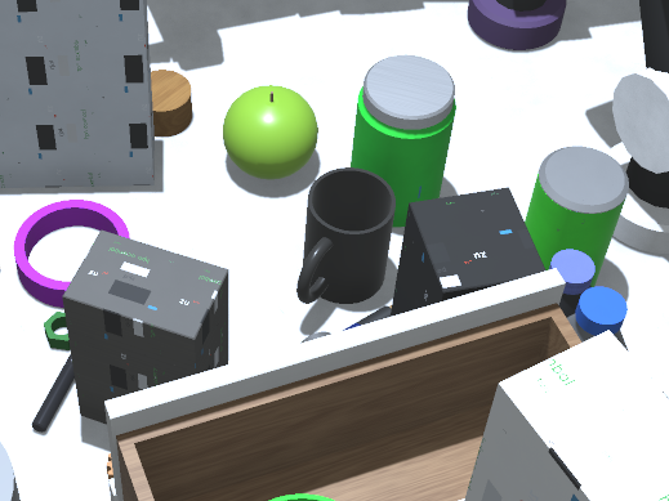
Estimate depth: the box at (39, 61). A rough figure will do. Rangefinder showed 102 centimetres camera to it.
The depth is 102 centimetres.
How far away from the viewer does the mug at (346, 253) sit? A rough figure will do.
Depth: 103 centimetres.
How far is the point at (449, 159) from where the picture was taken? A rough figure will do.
It's 118 centimetres away.
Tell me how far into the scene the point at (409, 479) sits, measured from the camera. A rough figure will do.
83 centimetres.
